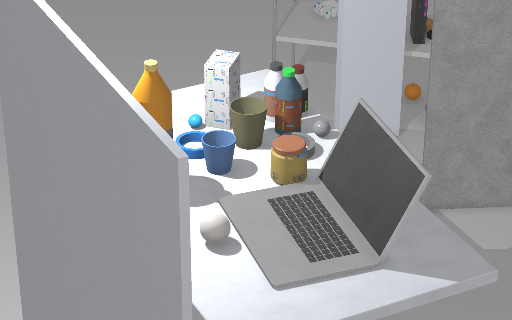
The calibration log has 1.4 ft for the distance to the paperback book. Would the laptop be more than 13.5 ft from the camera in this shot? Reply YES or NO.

NO

